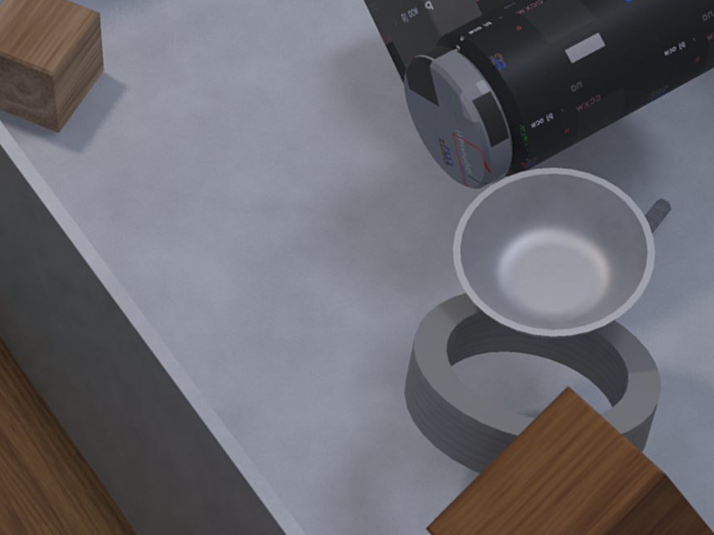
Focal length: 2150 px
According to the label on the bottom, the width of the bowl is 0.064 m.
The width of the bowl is 0.064 m.
